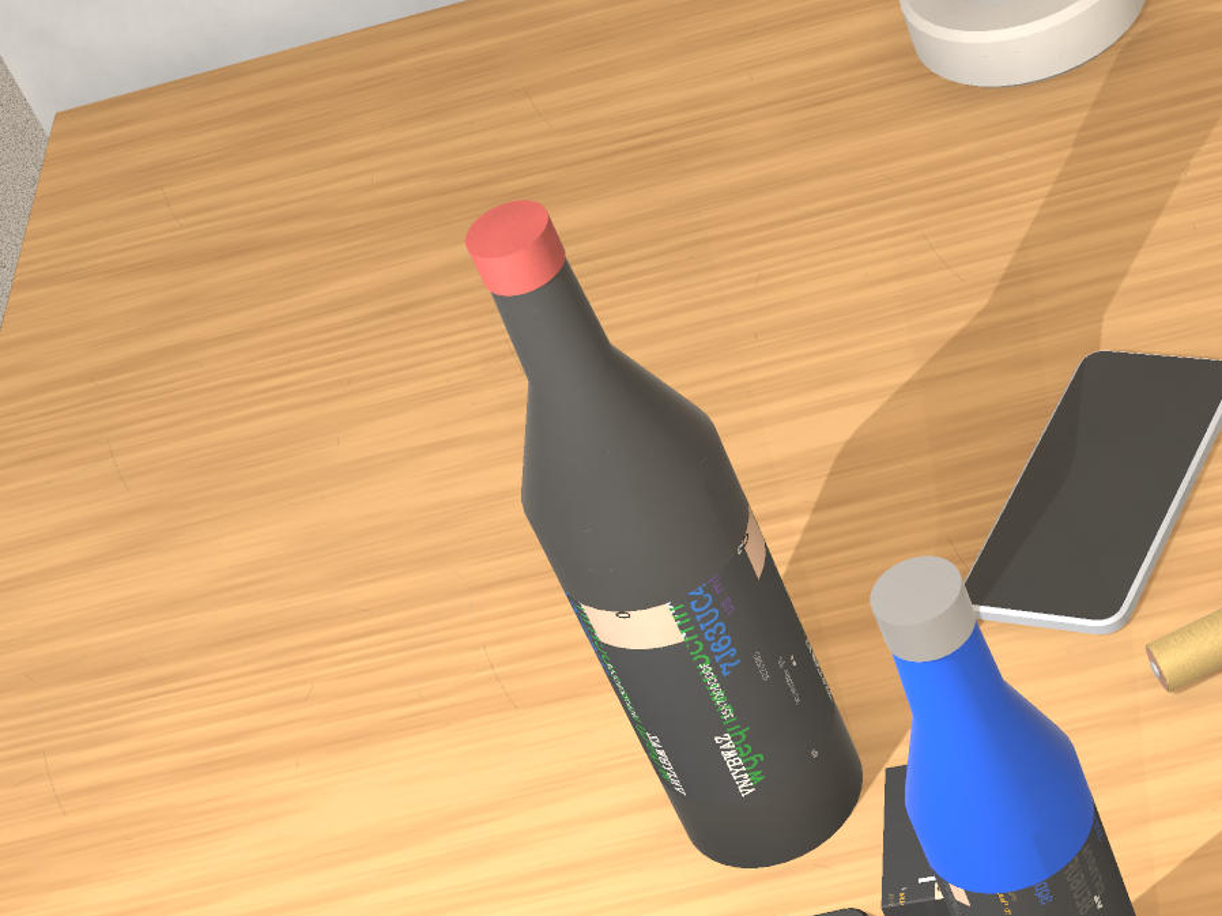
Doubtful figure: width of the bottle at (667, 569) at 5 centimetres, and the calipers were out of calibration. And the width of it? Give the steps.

Depth: about 114.6 cm
Edges: (558, 576), (739, 485)
Span in pixels = sqrt((739 - 558)^2 + (576 - 485)^2) = 203 px
Focal length: about 3150 px
Real span = depth * span in pixels / focal length = 114.6 * 203 / 3150 = 7.4 cm
